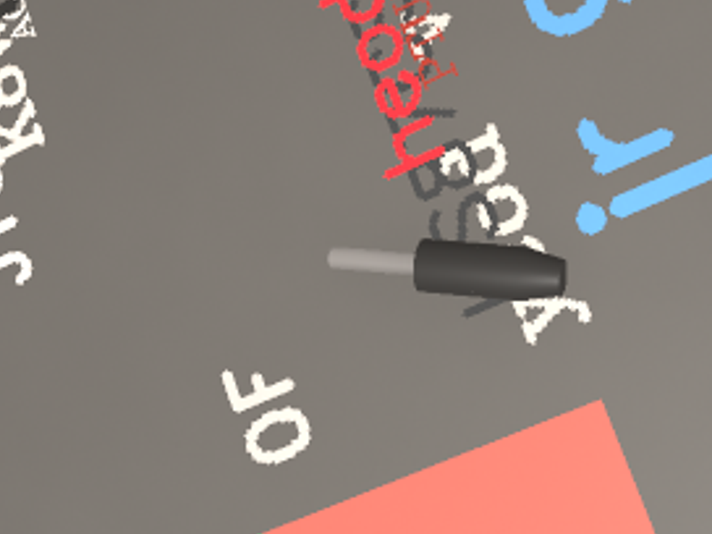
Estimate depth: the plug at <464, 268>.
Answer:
around 22 cm
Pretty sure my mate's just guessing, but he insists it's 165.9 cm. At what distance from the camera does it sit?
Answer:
around 22 cm
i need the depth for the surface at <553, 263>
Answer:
around 21.6 cm
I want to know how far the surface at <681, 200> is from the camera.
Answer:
around 21.7 cm
